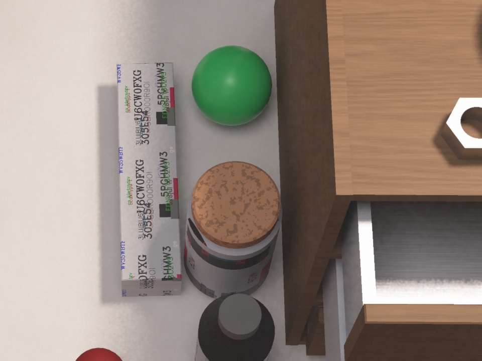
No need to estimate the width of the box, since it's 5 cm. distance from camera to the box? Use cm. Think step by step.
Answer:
True size ≈ 5.0 cm (as stated)
Opposite edges: (119, 180), (177, 179)
Apparent size = √((177 − 119)² + (180 − 179)²) = 58 px
Focal length ≈ 1350 px
Distance = focal length × true size / apparent size = 1350 × 5.0 / 58 = 116.4 cm
